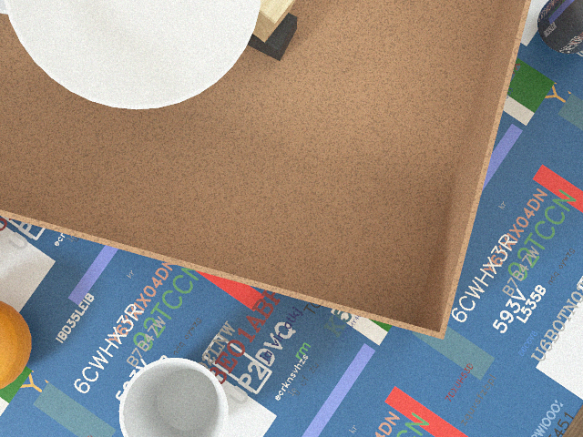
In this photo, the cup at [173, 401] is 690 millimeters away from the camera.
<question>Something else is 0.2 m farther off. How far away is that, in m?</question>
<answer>0.89</answer>
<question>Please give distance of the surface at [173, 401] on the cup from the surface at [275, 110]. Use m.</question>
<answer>0.264</answer>
